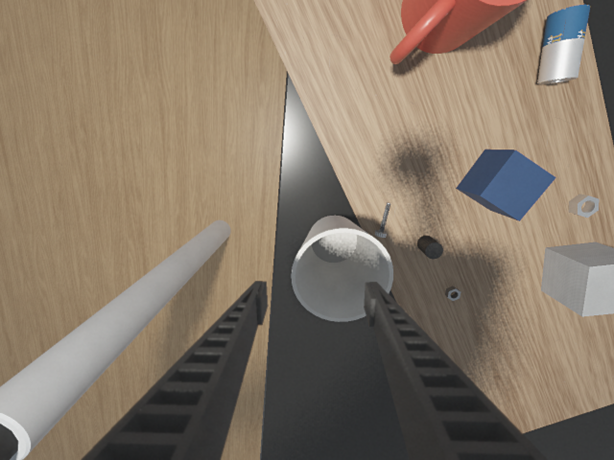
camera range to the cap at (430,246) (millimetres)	276
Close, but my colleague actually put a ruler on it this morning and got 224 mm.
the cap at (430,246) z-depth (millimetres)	224
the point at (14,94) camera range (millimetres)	910
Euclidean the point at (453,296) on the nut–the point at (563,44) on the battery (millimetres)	194
